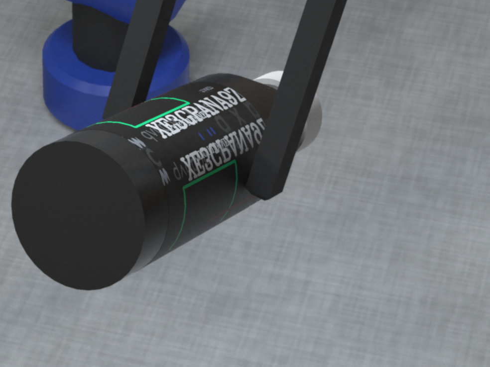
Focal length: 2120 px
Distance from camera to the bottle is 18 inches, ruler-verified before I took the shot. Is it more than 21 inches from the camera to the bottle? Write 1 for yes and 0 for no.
0
